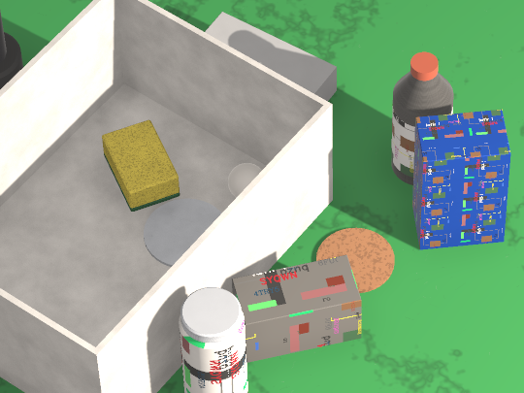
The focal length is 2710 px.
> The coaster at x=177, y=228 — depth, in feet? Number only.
9.9
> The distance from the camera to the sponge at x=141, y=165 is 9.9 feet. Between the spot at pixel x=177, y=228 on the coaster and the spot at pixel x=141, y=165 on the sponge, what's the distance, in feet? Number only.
0.3
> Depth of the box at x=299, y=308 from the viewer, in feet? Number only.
9.4
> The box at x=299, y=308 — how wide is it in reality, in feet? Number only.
0.4
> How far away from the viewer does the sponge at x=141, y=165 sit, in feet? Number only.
9.9
